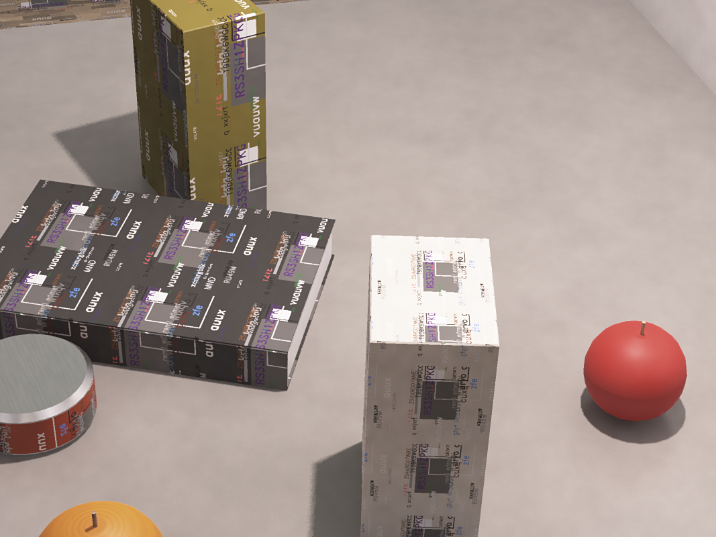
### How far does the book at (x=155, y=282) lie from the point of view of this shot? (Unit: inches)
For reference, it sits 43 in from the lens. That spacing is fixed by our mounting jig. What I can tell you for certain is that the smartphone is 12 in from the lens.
43 in

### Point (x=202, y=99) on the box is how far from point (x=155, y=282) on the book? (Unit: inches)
5.9 in

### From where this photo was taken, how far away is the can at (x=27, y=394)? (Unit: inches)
38.9 in

